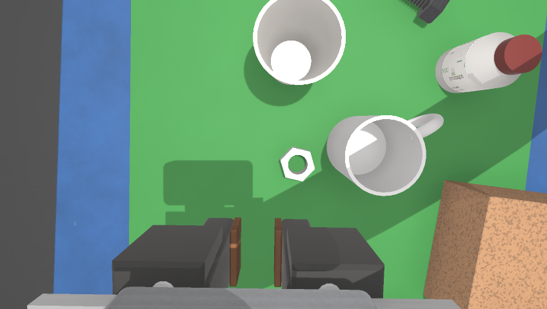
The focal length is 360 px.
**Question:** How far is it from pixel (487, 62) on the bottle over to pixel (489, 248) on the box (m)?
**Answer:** 0.161 m.

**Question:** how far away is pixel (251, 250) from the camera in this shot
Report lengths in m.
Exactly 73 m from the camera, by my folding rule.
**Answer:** That 73 m doesn't fit this picture. I'd estimate 0.398 m.

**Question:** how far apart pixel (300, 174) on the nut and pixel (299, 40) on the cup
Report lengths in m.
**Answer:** 0.138 m.

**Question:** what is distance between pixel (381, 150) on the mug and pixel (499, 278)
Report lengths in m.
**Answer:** 0.157 m.

